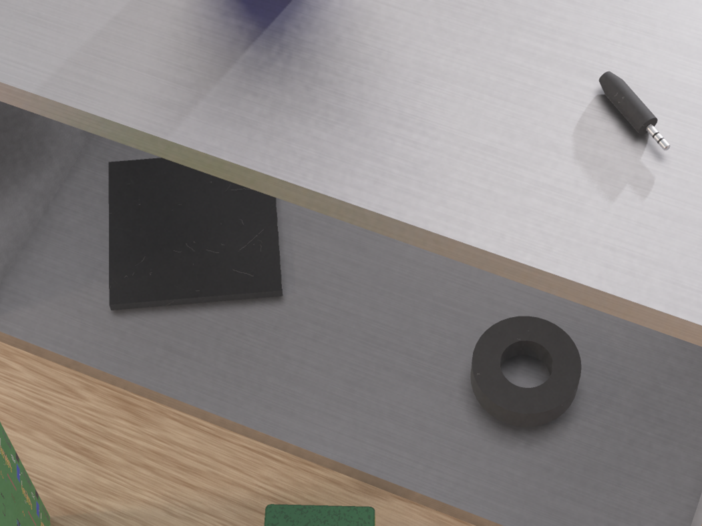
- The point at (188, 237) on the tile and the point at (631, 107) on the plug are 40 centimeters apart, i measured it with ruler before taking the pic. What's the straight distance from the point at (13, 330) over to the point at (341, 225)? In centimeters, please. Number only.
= 22.1
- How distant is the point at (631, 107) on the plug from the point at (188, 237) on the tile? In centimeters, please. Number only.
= 40
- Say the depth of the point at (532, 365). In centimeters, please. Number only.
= 95.5
